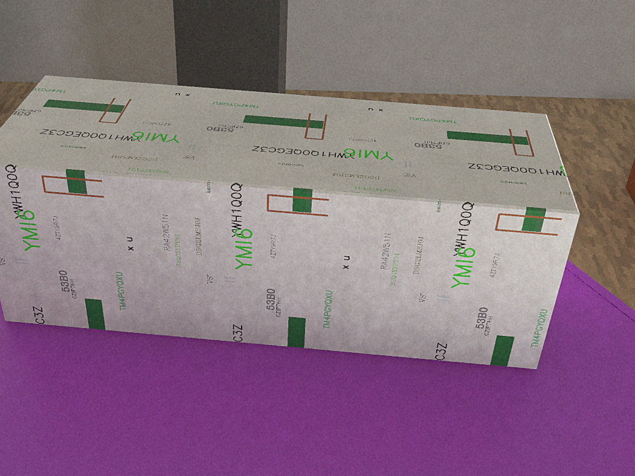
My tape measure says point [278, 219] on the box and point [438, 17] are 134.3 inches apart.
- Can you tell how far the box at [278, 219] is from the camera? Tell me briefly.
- That's 14.4 inches.
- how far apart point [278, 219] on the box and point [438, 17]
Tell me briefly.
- 134.3 inches
